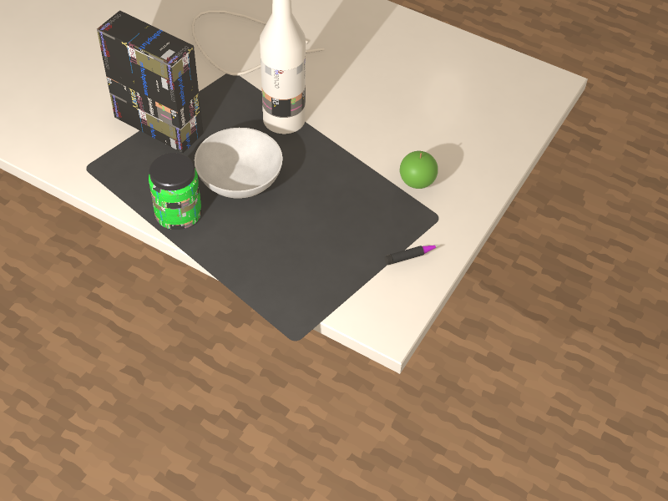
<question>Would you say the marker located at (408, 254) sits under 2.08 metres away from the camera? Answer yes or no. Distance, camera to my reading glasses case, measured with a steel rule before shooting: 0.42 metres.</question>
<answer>Yes.</answer>
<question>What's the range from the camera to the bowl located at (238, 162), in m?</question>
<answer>1.77</answer>
